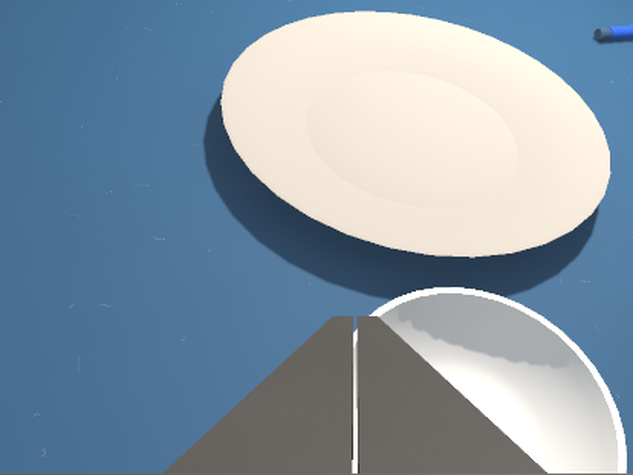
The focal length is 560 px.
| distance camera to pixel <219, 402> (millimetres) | 226 |
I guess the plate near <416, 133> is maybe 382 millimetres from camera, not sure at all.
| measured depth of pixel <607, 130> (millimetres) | 379 |
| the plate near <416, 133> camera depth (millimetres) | 349 |
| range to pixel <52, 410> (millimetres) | 220 |
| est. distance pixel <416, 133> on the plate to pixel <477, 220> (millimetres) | 82 |
